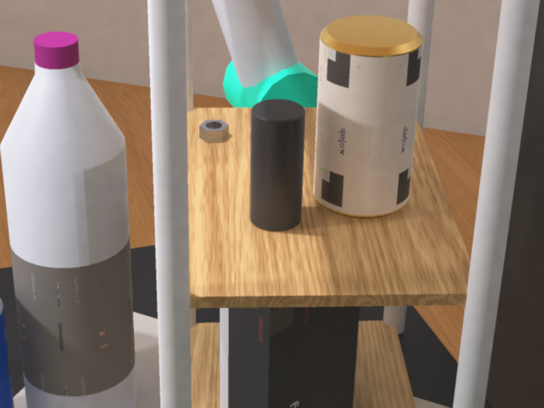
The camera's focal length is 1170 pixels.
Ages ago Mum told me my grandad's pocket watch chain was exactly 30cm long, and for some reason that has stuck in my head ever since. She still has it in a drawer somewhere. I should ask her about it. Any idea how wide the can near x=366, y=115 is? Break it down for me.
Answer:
Distance: about 76.3 cm
Opposite edges: (317, 114), (415, 119)
Span in pixels = sqrt((415 - 317)^2 + (119 - 114)^2) = 98 px
Real span = distance * span in pixels / focal length = 76.3 * 98 / 1170 = 6.4 cm
